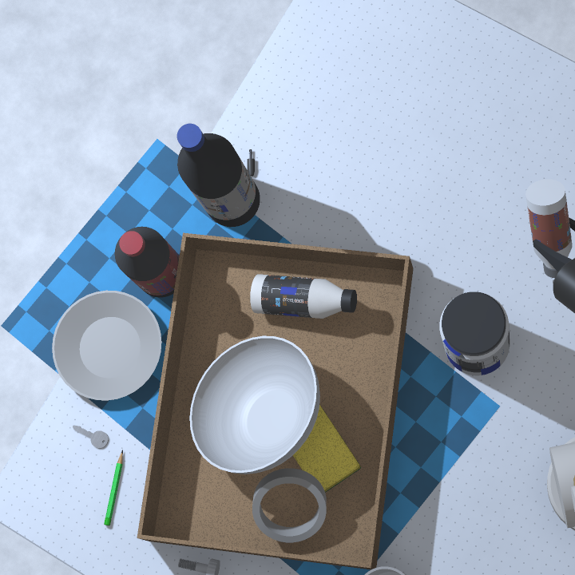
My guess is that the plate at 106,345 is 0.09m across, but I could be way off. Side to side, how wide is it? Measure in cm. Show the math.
Depth: about 224.5 cm
Opposite edges: (53, 345), (160, 345)
Span in the image = 160 - 53 = 107 px
Focal length: about 1680 px
Physical span = depth * span in the image / focal length = 224.5 * 107 / 1680 = 14.3 cm
